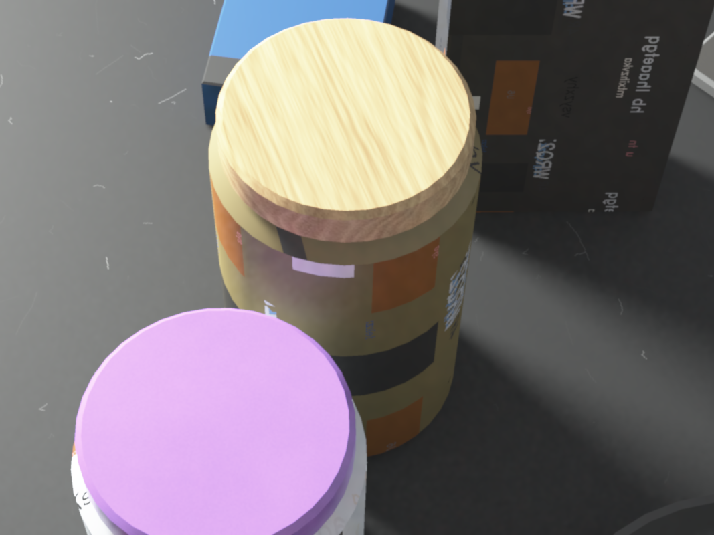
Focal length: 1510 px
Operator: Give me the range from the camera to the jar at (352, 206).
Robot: roughly 428 mm
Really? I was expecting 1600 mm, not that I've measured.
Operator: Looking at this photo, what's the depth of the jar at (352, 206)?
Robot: roughly 428 mm
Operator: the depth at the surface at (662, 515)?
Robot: roughly 501 mm
